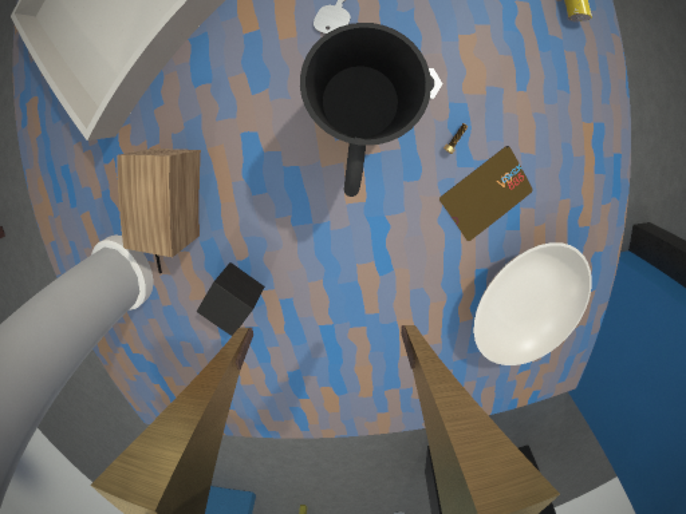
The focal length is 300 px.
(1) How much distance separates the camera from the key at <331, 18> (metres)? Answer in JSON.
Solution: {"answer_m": 0.195}
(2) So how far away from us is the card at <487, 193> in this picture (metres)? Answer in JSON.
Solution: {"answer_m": 0.253}
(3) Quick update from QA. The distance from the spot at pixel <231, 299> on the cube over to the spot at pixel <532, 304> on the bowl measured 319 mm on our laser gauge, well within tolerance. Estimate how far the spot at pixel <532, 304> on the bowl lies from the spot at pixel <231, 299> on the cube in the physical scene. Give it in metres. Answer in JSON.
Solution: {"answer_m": 0.319}
